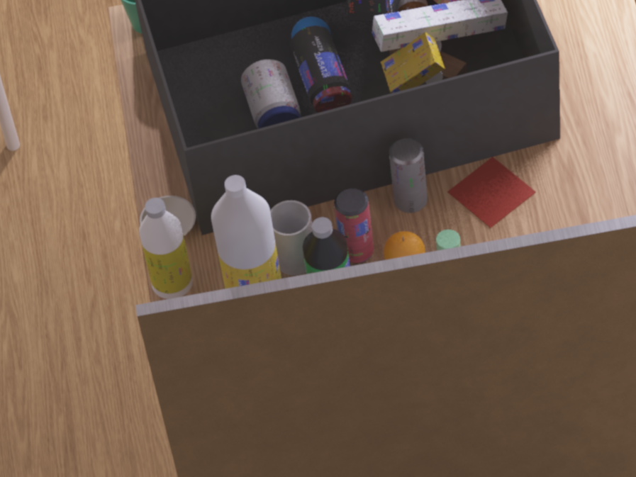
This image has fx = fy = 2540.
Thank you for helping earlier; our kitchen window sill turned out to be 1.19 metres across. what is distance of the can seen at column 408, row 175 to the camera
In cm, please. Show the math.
Actual size ≈ 5.2 cm
Endpoints: (391, 177), (425, 174)
Size in the image = sqrt((425 - 391)^2 + (177 - 174)^2) = 34 px
Distance from the camera = focal length * actual size / size in the image = 2540 * 5.2 / 34 = 388.5 cm
